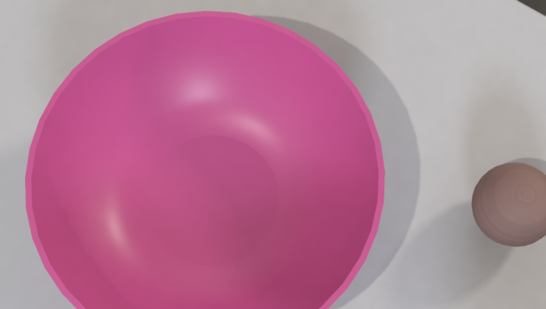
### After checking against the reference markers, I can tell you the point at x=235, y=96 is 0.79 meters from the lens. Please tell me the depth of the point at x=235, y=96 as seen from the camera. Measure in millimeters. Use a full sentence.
The distance between the lens and the point at x=235, y=96 is 790 mm.

